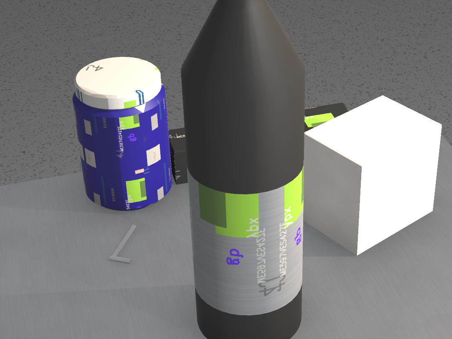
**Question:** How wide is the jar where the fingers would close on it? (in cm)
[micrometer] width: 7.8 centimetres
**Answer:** 7.8 cm

